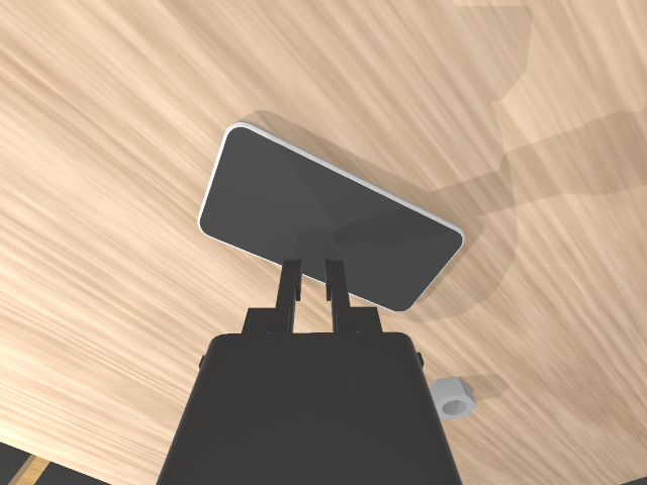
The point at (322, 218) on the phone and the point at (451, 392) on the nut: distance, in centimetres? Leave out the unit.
18.6

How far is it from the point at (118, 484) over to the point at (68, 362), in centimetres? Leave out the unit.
21.8

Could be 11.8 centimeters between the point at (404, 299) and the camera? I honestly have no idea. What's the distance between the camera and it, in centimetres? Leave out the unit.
21.4

